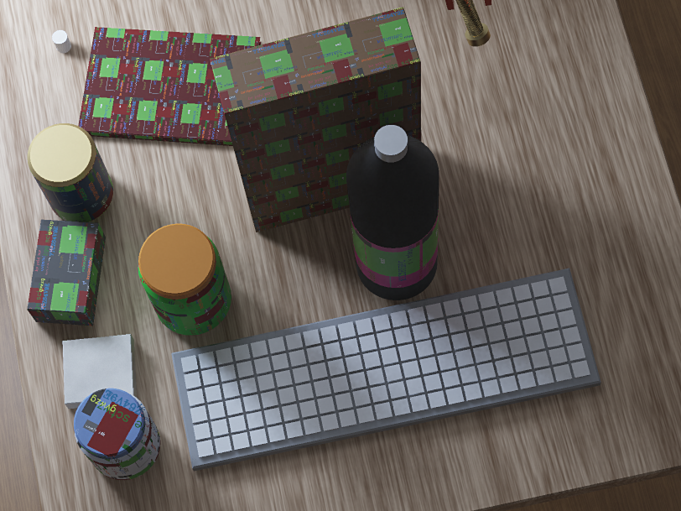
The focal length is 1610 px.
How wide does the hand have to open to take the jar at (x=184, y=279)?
approximately 0.08 m
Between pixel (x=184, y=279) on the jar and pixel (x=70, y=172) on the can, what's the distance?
approximately 0.18 m
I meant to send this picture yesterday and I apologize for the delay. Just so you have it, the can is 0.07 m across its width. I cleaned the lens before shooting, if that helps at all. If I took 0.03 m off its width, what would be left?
0.04 m
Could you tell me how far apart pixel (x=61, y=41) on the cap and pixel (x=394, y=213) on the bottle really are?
approximately 0.52 m
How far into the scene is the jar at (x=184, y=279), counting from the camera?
approximately 1.58 m
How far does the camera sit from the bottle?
approximately 1.47 m
